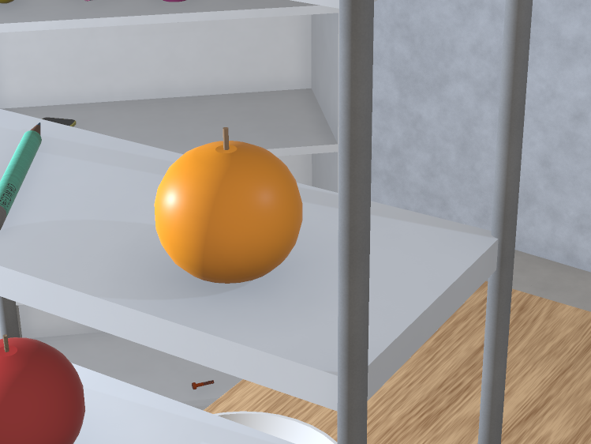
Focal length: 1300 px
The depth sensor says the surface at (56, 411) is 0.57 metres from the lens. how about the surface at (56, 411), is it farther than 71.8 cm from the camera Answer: No.
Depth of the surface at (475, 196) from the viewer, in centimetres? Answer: About 266 cm.
